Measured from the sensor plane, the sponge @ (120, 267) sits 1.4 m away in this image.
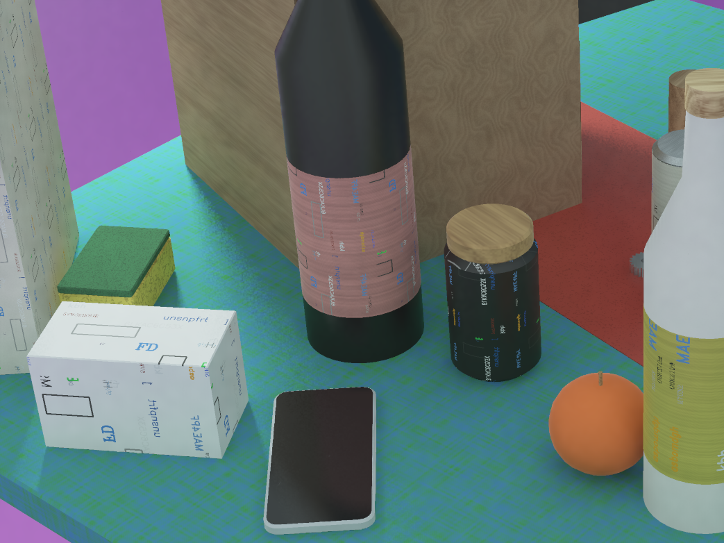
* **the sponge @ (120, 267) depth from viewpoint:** 1.4 m.
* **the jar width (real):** 0.06 m.
